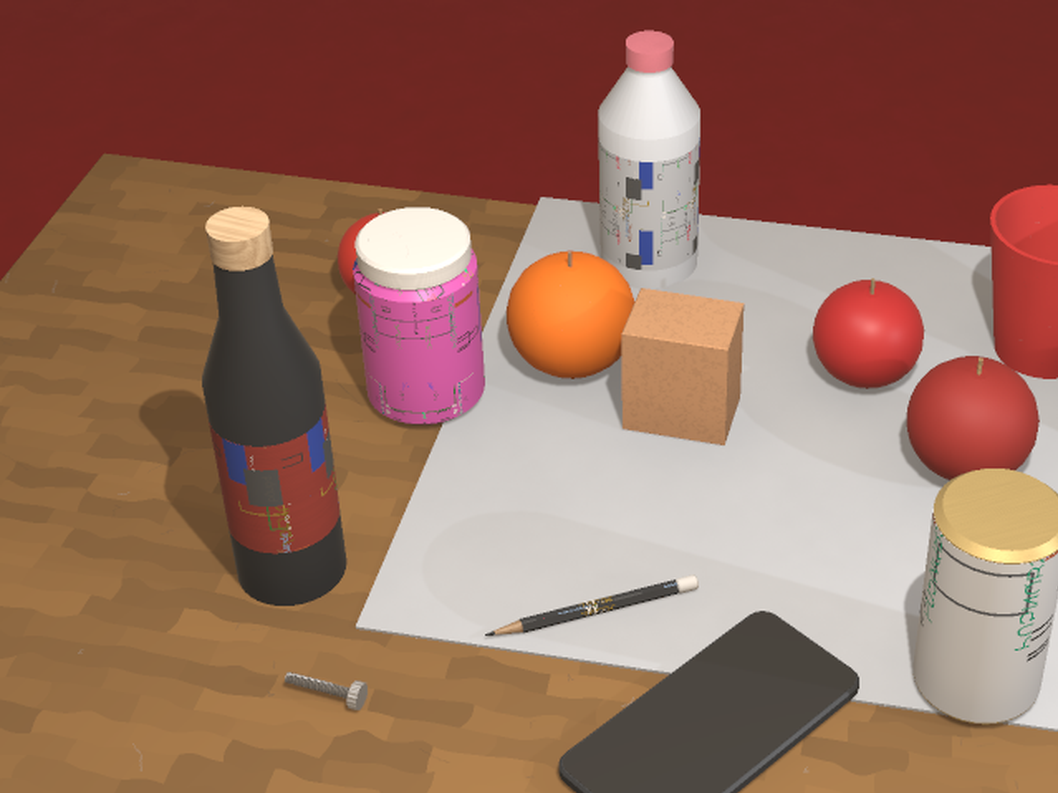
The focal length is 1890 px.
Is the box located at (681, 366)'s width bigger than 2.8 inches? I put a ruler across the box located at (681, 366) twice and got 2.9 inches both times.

yes

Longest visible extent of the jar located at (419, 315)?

about 5.3 inches

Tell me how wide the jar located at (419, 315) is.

about 2.8 inches

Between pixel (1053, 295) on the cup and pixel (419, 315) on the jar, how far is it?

about 15.4 inches

